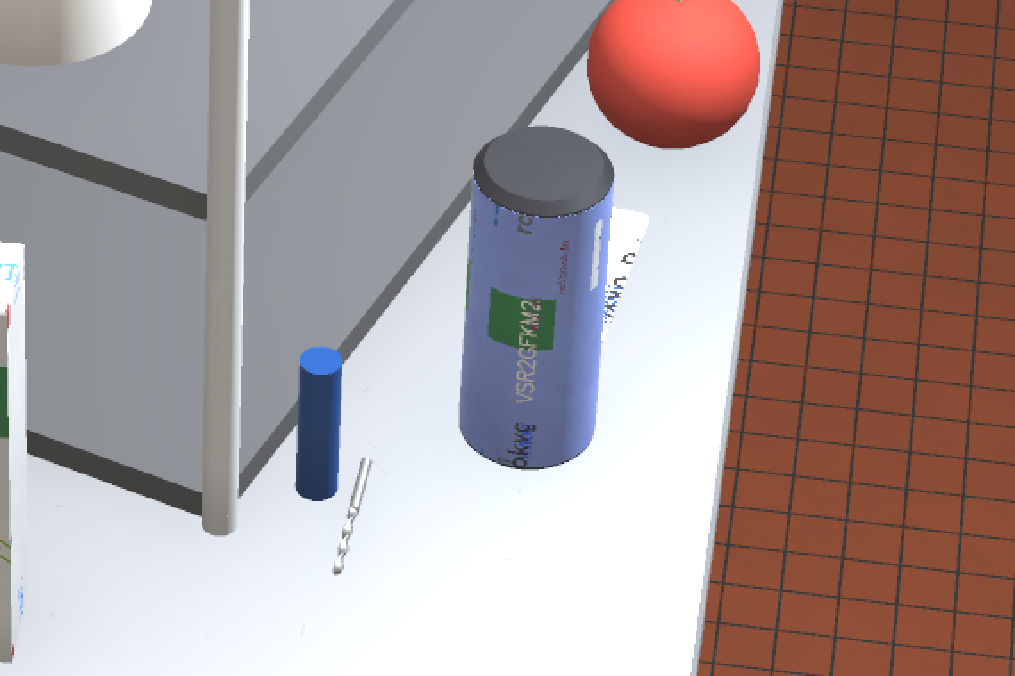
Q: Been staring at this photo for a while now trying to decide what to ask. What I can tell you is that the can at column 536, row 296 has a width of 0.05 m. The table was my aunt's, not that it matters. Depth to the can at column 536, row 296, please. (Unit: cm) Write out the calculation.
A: Physical size ~ 5.0 cm, as given
Edges: (465, 294), (602, 302)
Size in pixels = sqrt((602 - 465)**2 + (302 - 294)**2) = 137 px
Focal length ~ 5140 px
Depth = focal length * physical size / size in pixels = 5140 * 5.0 / 137 = 187.6 cm
